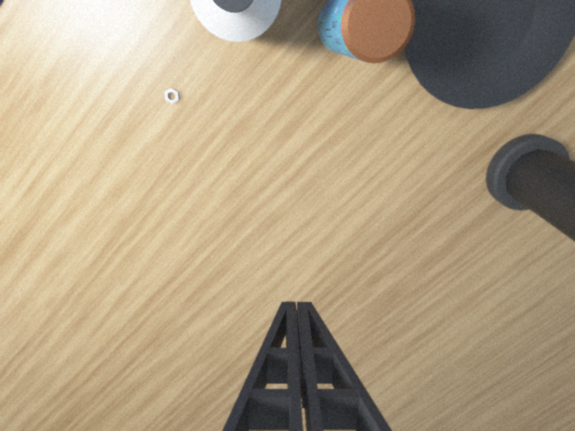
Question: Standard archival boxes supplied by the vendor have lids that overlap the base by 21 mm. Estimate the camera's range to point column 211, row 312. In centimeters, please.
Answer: 54.2

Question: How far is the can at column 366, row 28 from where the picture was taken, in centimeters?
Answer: 28.2

